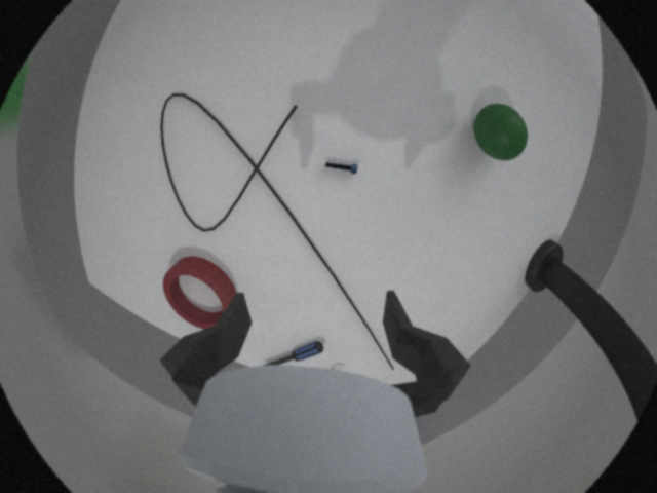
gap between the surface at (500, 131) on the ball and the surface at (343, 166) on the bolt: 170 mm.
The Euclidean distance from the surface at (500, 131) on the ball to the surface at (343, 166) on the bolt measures 170 mm.
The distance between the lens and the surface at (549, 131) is 183 mm.
